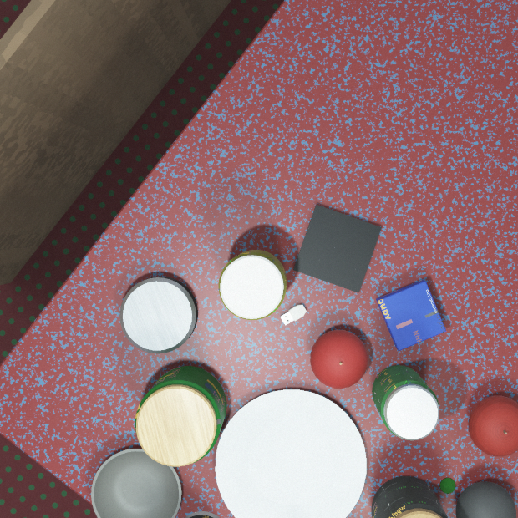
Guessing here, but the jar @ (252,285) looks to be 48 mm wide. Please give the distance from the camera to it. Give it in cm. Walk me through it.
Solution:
Physical size ~ 6.8 cm
Edge pixels: (219, 284), (286, 284)
Apparent size = 286 - 219 = 67 px
Focal length ~ 1040 px
Depth = focal length * physical size / apparent size = 1040 * 6.8 / 67 = 105.6 cm
